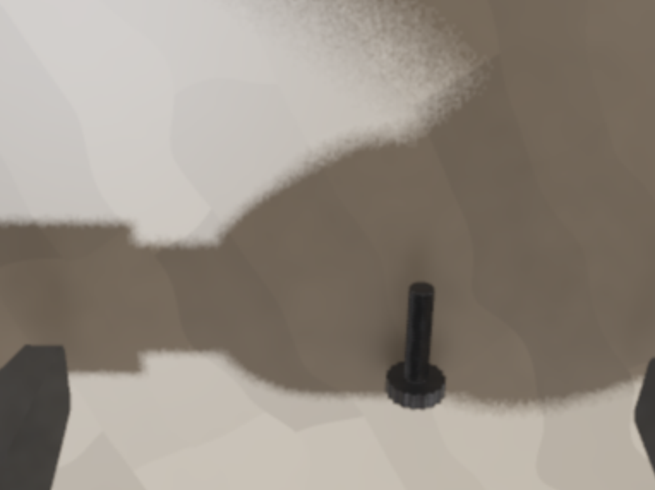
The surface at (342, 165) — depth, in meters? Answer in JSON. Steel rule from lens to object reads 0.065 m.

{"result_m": 0.065}

